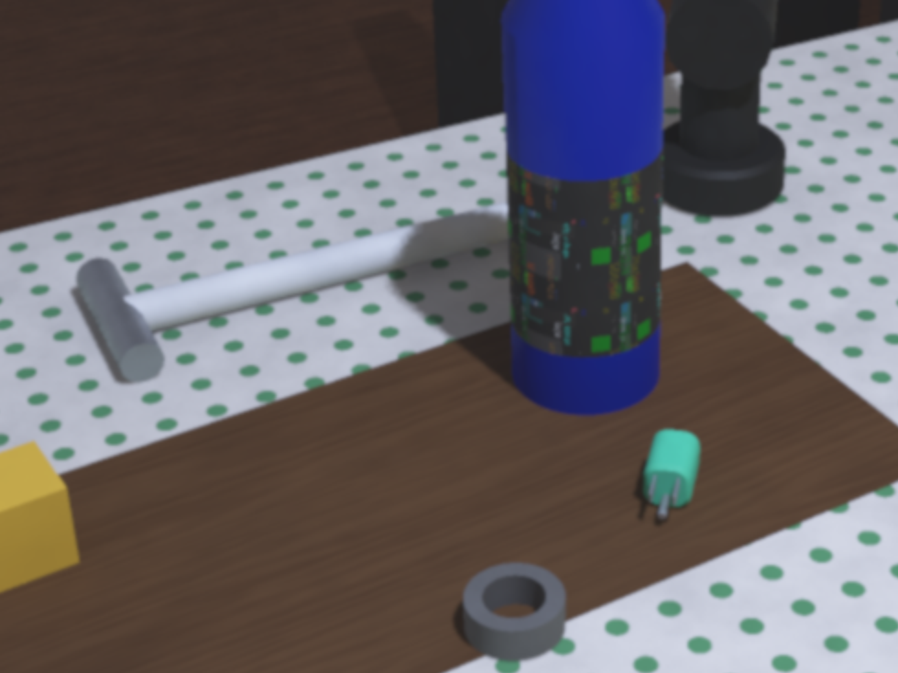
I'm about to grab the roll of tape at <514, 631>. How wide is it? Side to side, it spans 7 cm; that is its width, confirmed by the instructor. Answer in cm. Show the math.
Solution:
True size = 7.0 cm, as given
So the width is 7.0 cm.
